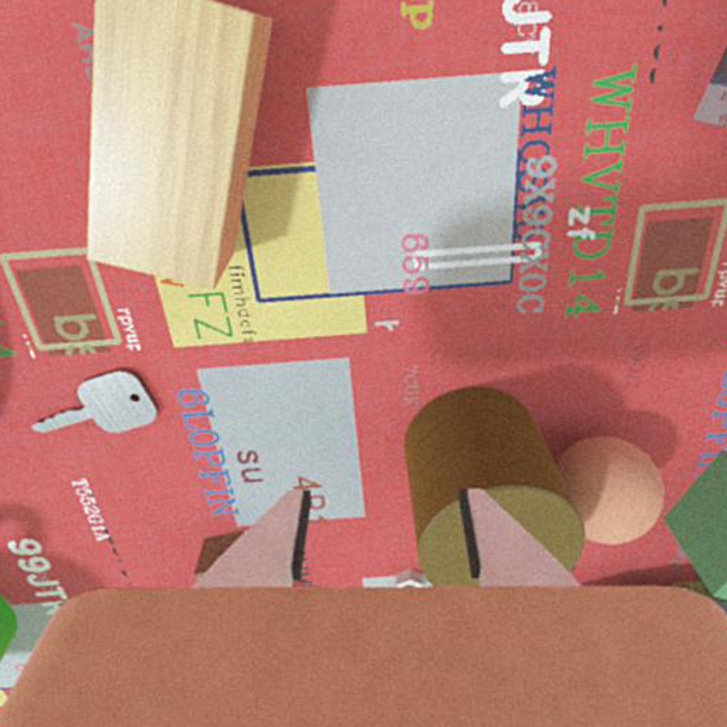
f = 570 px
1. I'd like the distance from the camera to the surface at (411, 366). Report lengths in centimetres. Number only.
22
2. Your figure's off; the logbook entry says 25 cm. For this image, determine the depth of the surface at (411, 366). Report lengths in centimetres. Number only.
25
